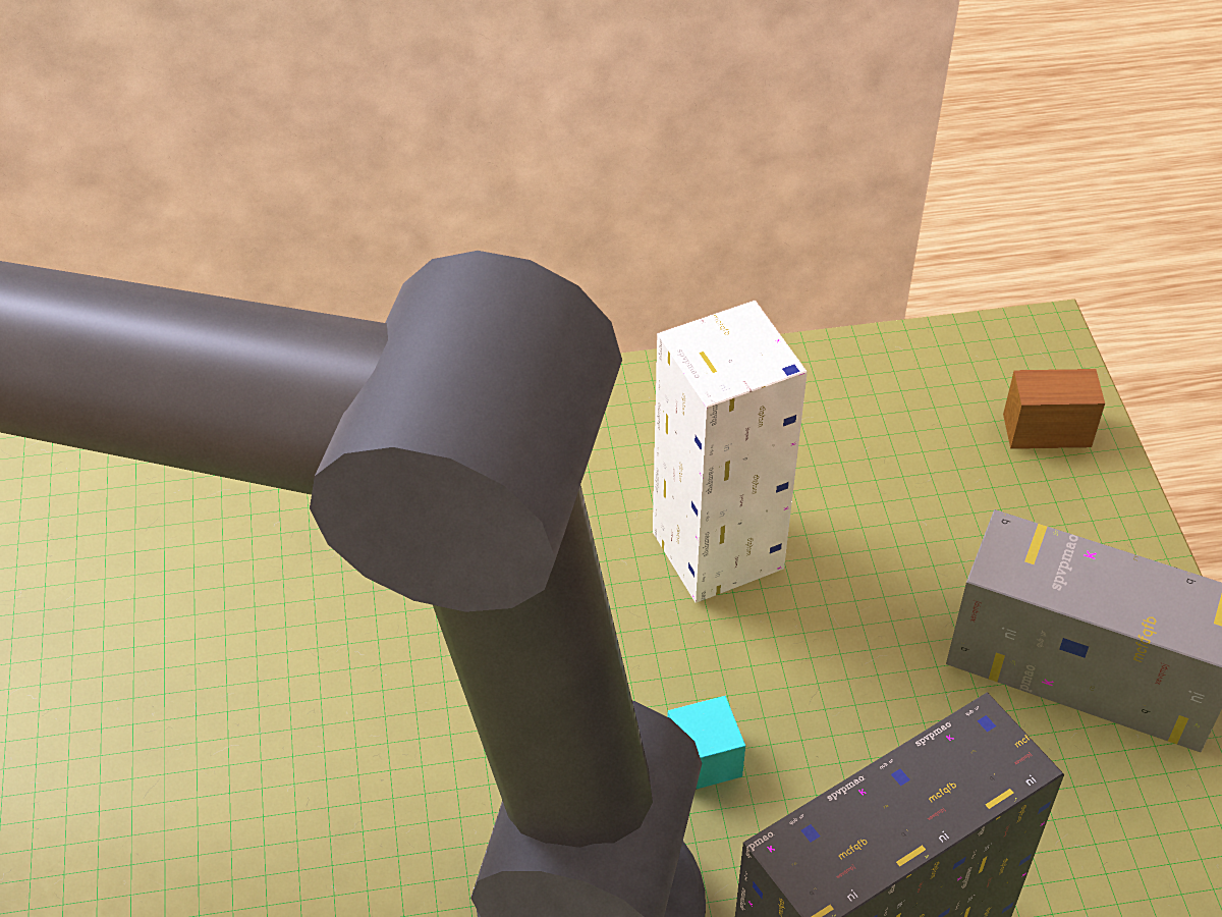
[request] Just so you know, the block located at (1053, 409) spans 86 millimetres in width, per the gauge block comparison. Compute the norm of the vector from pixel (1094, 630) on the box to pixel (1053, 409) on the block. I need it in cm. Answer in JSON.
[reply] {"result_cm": 27.9}
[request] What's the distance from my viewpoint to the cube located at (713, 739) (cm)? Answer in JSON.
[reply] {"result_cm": 137.7}
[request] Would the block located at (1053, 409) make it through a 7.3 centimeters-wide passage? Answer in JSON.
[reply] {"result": false}
